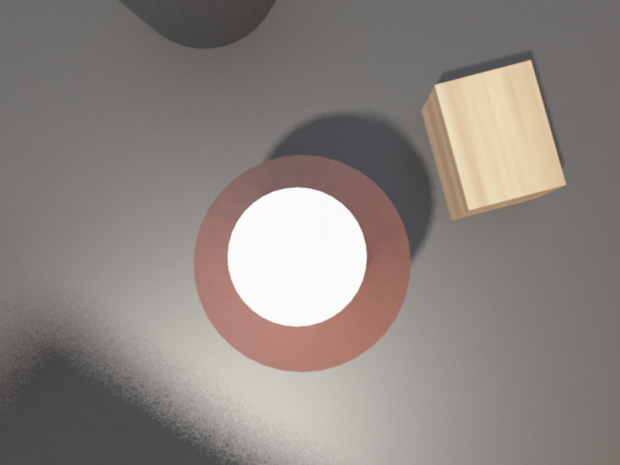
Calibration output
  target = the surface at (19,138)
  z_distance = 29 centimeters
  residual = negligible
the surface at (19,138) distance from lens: 29 centimeters
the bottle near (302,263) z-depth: 17 centimeters
